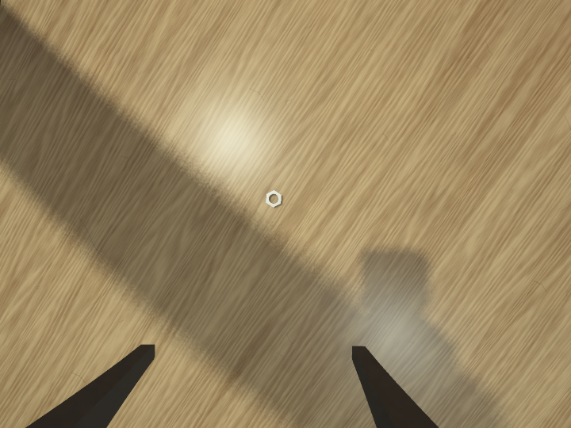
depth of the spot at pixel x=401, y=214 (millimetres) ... 338
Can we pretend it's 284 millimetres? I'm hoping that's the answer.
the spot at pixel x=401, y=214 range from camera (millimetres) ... 338
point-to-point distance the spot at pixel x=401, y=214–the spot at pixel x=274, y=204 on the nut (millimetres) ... 143
